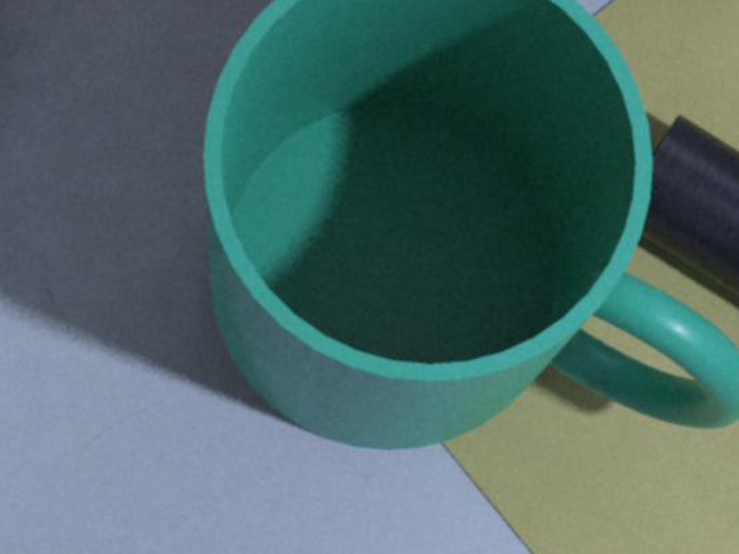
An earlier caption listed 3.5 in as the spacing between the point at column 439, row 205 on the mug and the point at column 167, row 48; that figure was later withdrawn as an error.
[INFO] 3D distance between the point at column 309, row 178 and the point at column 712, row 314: 3.7 in.
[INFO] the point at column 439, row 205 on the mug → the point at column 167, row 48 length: 2.8 in.
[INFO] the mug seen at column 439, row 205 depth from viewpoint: 21.3 in.
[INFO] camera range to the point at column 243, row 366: 20.6 in.
